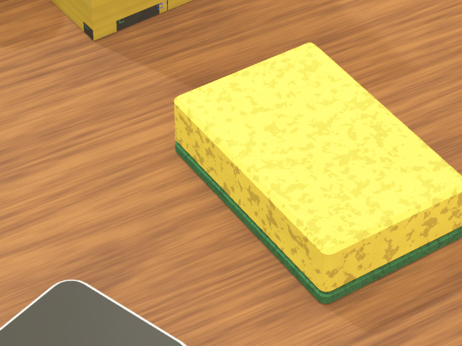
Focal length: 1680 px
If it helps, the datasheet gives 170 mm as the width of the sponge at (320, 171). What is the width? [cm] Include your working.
Physical span = 17.0 cm (your figure)
Answer: 17.0 cm
